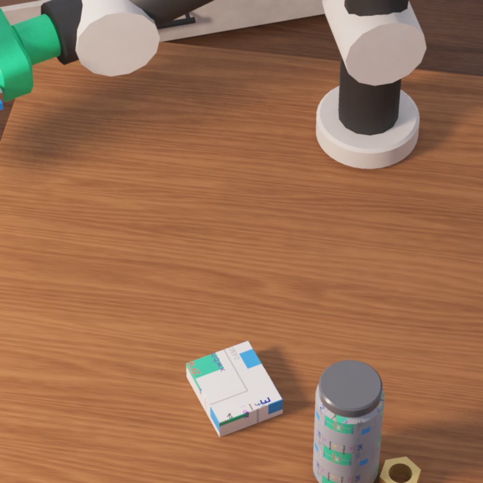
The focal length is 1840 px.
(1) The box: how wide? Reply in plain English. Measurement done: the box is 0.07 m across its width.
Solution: For the box, the width is 0.07 m.
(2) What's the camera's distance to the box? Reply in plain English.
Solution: The depth of the box is 1.76 m.
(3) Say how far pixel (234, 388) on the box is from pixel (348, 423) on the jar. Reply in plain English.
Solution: Straight-line distance, pixel (234, 388) on the box to pixel (348, 423) on the jar: 0.18 m.
